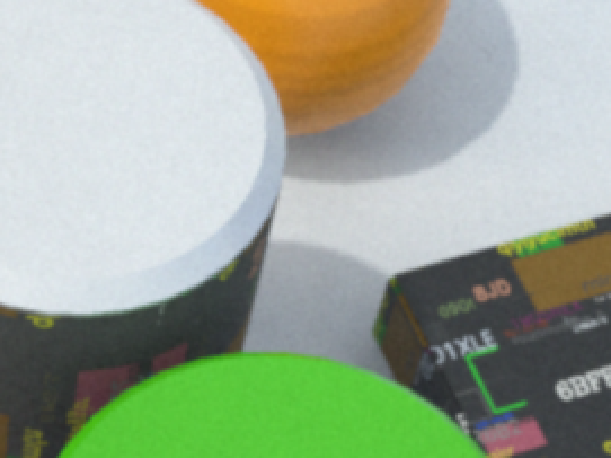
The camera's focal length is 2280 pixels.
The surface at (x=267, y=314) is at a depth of 0.499 meters.
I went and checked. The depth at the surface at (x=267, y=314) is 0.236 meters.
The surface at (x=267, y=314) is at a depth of 0.236 meters.
